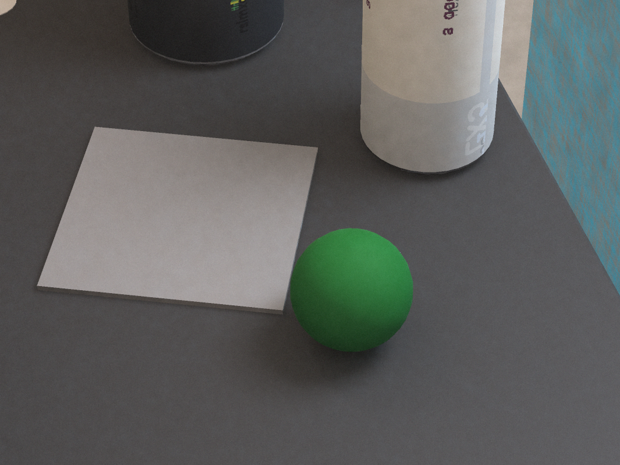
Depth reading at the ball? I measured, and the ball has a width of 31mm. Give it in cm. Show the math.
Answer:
True size: about 3.1 cm (as stated)
Edge pixels: (290, 290), (412, 290)
Size in the image = 412 - 290 = 122 px
Focal length: about 1760 px
Depth = focal length * true size / size in the image = 1760 * 3.1 / 122 = 44.7 cm
